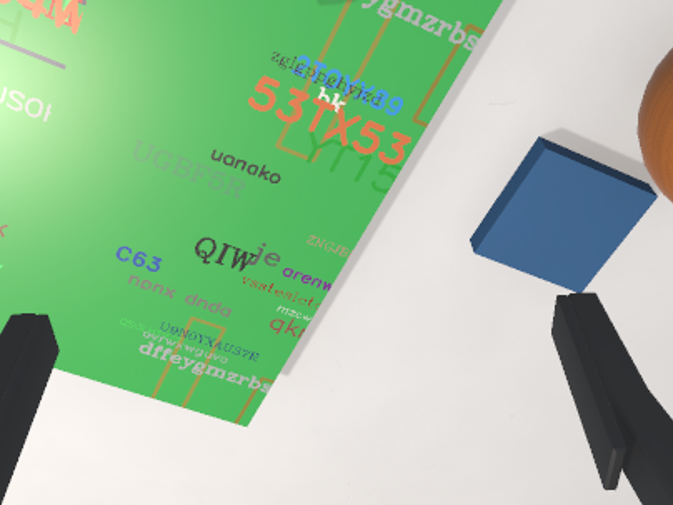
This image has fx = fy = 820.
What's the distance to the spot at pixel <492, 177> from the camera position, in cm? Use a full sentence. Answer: The spot at pixel <492, 177> is at a depth of 29.4 cm.
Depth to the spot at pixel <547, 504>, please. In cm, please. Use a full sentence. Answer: The camera depth at the spot at pixel <547, 504> is 40 cm.
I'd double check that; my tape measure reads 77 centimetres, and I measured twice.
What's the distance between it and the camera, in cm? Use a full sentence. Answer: Measured from the camera, the spot at pixel <547, 504> is 77 cm away.
